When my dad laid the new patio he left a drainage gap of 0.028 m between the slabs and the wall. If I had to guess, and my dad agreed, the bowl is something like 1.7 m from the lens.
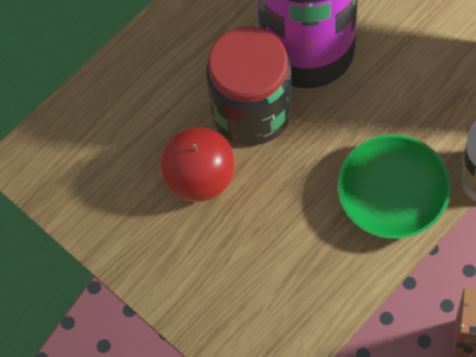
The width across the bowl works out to 0.1 m.
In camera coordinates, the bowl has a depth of 1.4 m.
